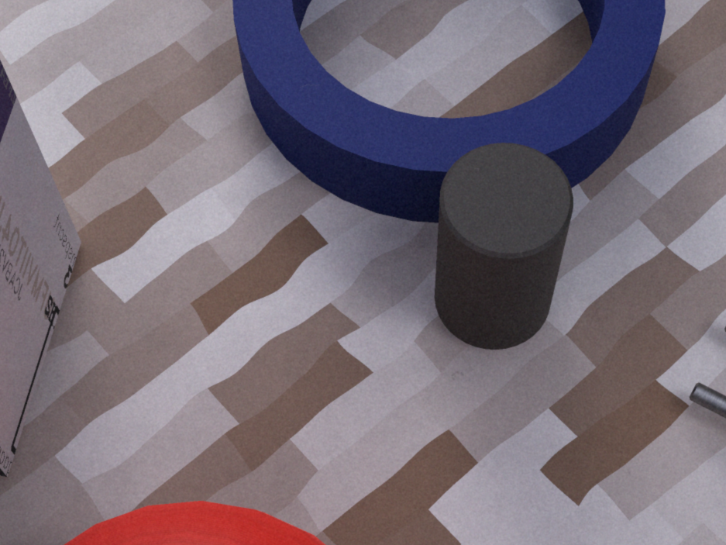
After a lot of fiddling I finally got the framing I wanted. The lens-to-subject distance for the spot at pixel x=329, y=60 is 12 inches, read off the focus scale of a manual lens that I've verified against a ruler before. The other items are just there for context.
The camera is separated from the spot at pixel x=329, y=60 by 12 inches.
